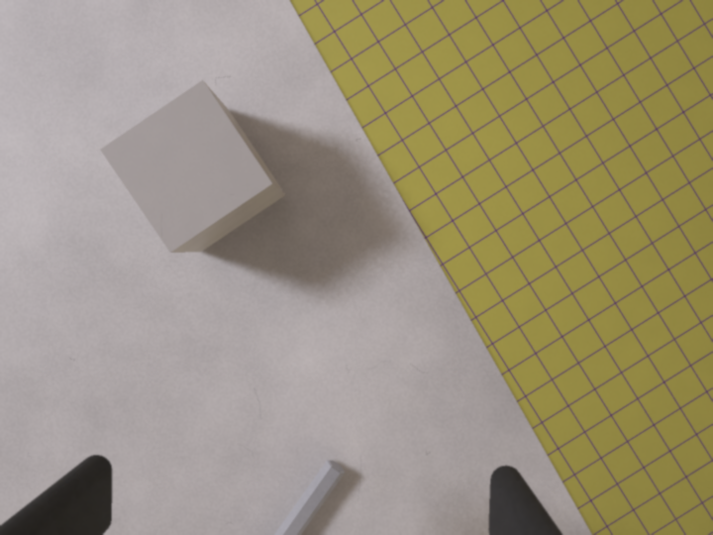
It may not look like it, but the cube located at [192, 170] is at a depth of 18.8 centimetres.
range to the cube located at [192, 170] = 18.8 centimetres
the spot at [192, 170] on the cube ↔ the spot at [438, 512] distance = 15.3 centimetres
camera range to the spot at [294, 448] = 22.9 centimetres
